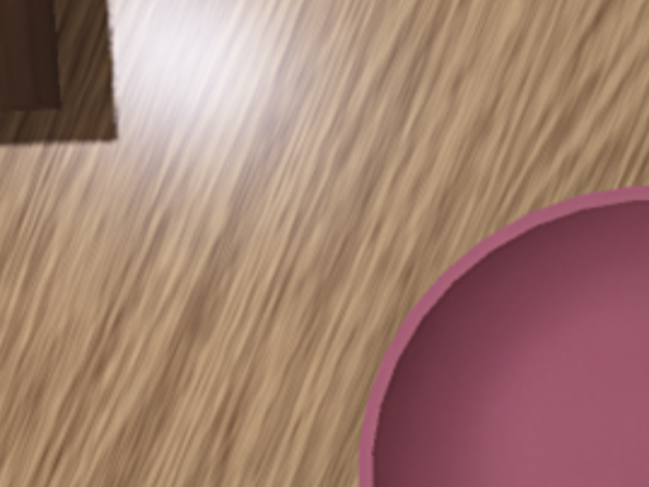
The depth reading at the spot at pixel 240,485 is 8.6in.
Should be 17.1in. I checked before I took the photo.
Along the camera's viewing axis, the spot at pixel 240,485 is 17.1in out.
